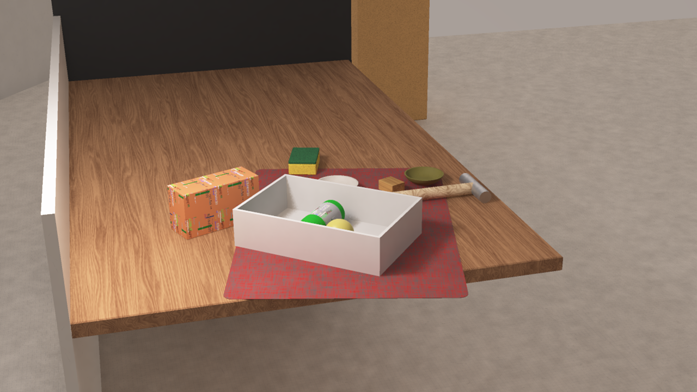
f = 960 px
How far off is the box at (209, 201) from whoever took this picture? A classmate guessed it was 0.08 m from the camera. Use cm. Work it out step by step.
Actual size ≈ 18.0 cm
Opposite edges: (170, 214), (258, 191)
Size in the image = √((258 − 170)² + (214 − 191)²) = 91 px
Depth = focal length × actual size / size in the image = 960 × 18.0 / 91 = 189.9 cm
